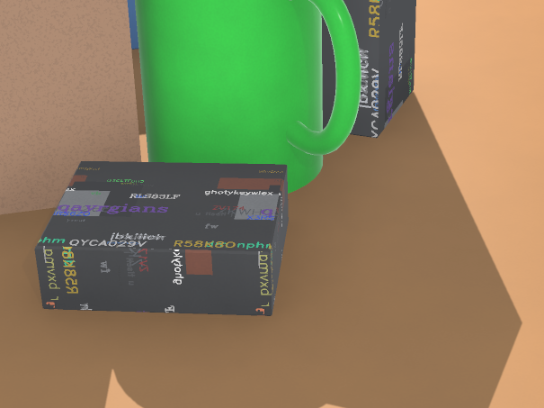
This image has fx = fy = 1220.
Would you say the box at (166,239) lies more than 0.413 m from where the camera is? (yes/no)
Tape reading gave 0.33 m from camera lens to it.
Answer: No.
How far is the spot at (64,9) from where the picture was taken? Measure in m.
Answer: 0.363 m from the camera.
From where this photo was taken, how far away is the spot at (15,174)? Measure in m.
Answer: The depth is 0.383 m.
